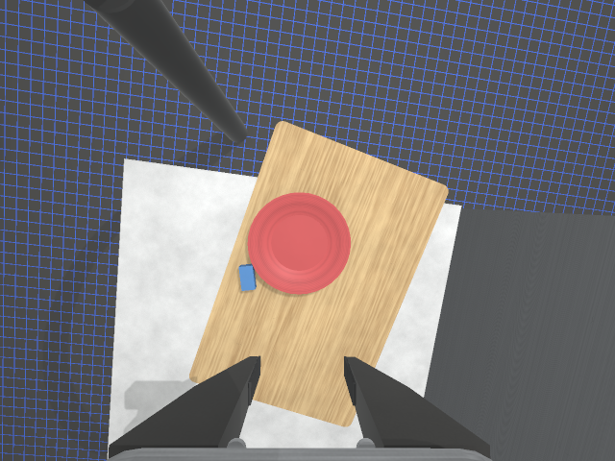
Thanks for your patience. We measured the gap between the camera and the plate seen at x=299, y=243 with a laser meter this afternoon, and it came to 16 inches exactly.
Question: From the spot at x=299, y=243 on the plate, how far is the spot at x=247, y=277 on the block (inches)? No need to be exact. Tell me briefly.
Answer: Straight line: 4 inches.

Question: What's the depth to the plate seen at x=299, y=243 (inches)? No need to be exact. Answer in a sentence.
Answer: It's 16 inches, as stated.

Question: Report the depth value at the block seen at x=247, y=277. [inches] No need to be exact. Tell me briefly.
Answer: 16 inches from the camera.

